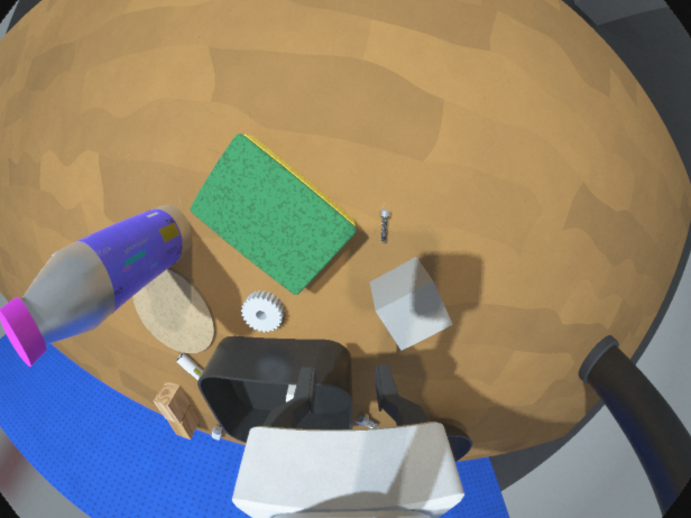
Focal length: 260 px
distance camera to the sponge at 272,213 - 15.1 centimetres
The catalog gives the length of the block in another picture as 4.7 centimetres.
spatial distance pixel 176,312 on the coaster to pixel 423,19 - 32.4 centimetres
